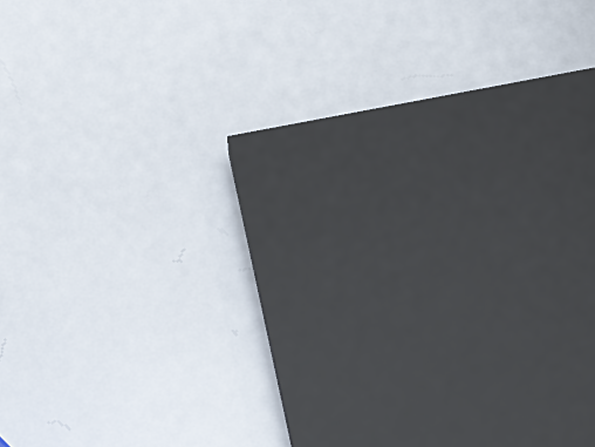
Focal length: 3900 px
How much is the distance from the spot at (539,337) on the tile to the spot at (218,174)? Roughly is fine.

The distance is about 3 in.

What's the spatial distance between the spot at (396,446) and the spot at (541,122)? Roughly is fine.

That's roughly 3 in.

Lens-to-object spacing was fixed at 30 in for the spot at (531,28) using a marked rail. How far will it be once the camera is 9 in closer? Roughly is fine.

It works out to 21 in.

